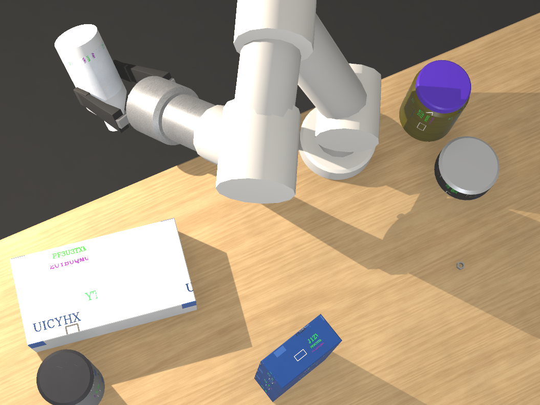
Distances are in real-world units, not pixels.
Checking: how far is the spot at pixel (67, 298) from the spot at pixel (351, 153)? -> Approx. 16.6 inches
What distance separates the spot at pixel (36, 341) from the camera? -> Approx. 44.8 inches
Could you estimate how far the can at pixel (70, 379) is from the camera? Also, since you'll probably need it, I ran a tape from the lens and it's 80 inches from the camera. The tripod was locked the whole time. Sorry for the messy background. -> 80 inches
